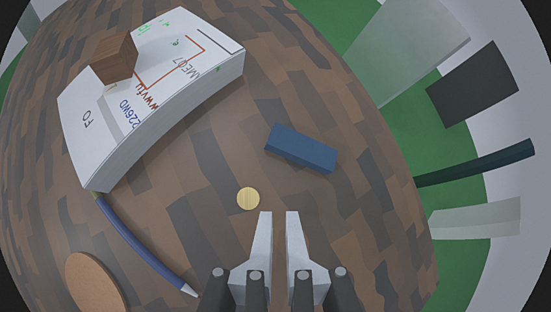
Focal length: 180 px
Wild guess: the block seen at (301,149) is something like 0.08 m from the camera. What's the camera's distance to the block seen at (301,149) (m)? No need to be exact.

Looks like 0.15 m.

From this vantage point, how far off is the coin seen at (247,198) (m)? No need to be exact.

0.14 m.

